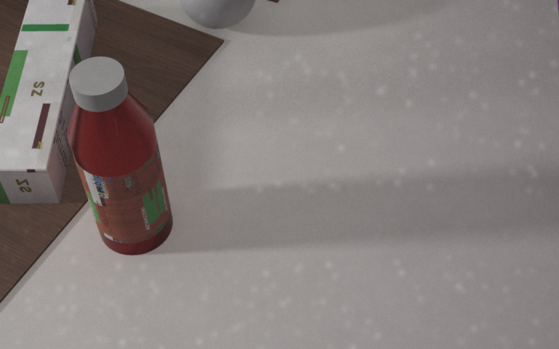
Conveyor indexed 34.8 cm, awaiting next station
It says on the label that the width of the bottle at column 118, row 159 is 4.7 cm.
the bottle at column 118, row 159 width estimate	4.7 cm
